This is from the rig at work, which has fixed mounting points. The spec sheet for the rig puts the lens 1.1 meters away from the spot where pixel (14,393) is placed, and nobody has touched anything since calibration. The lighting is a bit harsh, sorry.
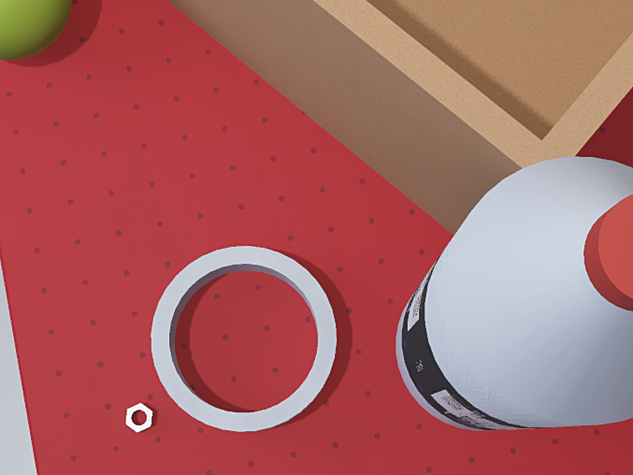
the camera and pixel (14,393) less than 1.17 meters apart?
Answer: yes
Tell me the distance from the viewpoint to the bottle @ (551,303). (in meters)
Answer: approx. 0.291 meters
